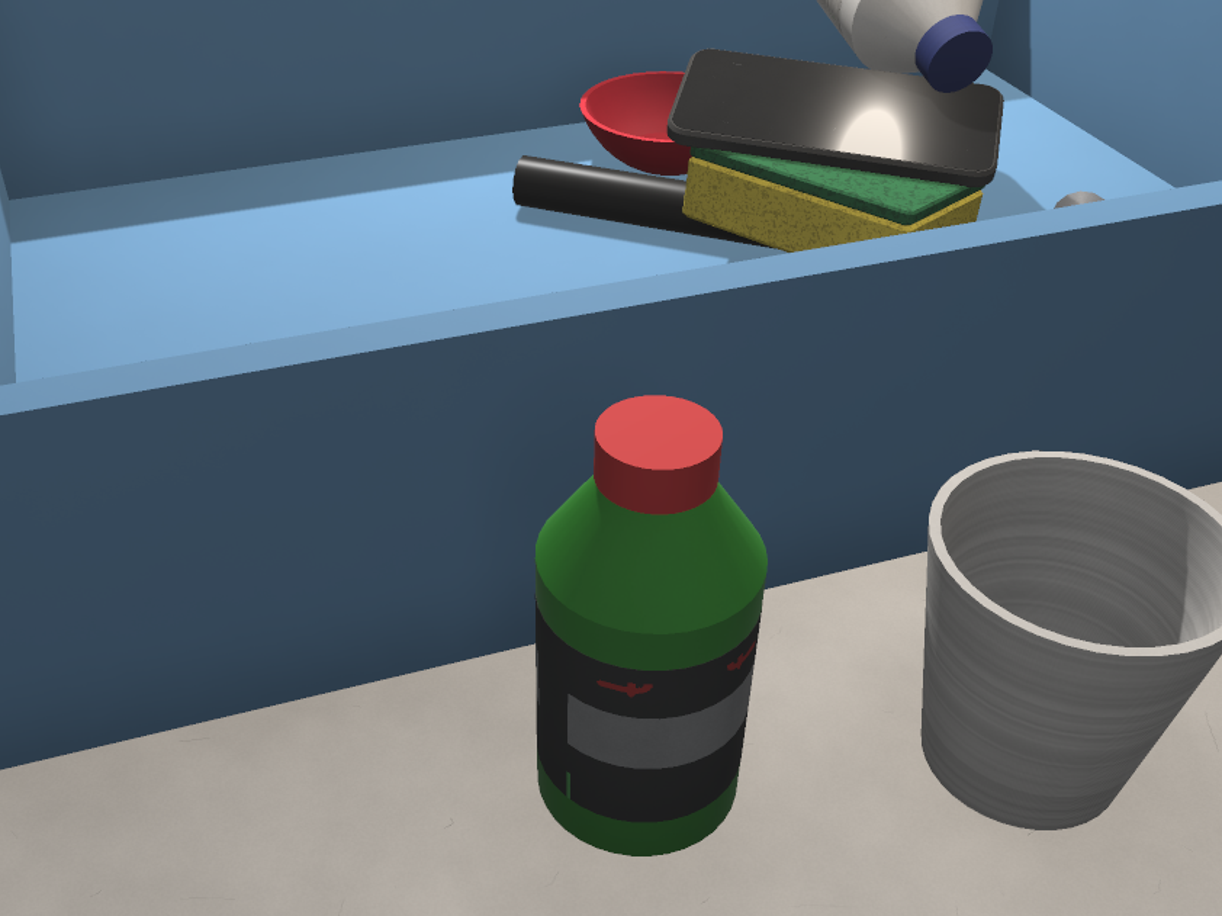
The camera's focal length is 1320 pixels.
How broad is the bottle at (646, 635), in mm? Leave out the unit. 56
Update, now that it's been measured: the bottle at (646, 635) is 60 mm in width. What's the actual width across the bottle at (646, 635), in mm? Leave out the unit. 60
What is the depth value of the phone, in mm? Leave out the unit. 618
